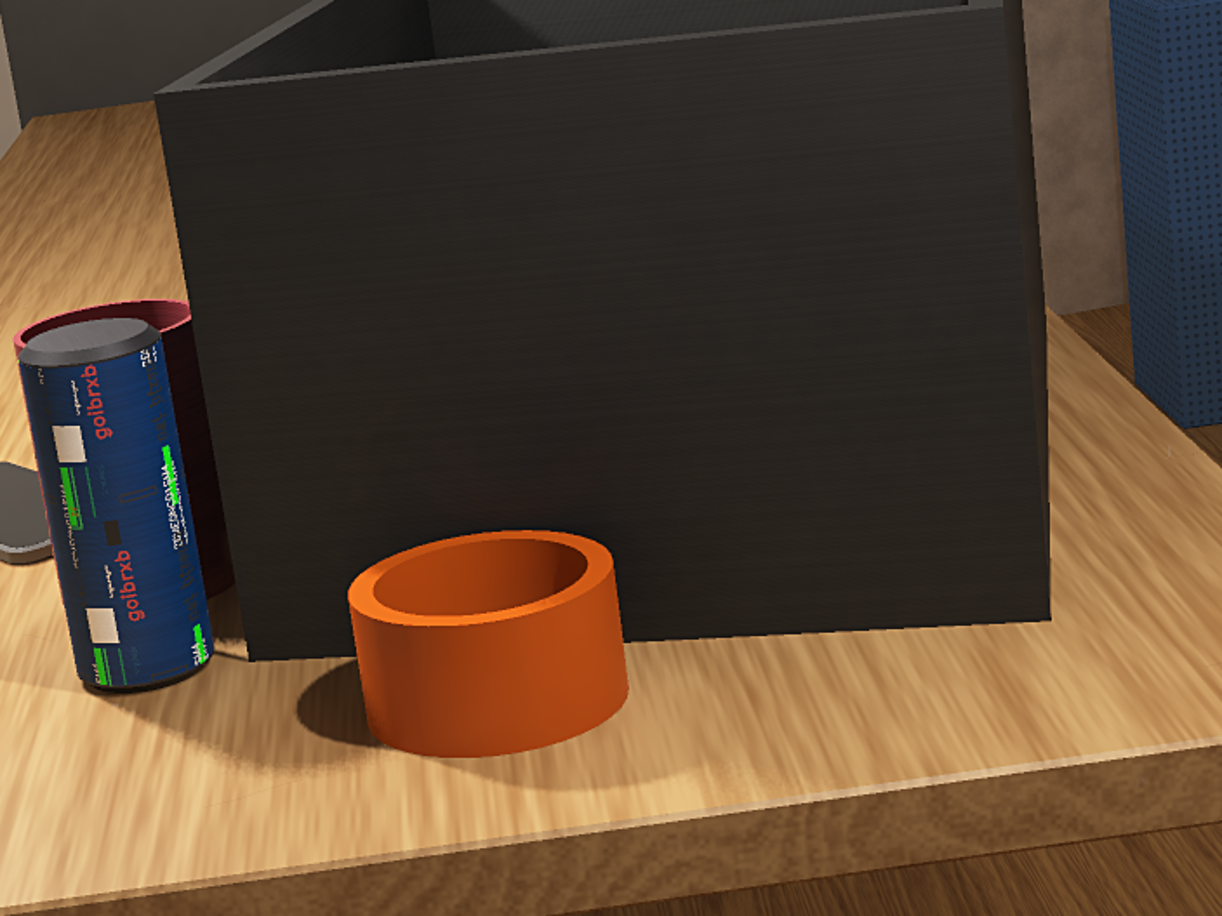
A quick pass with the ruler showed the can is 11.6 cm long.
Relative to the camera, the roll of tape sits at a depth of 73.4 cm.
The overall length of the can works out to 11.6 cm.
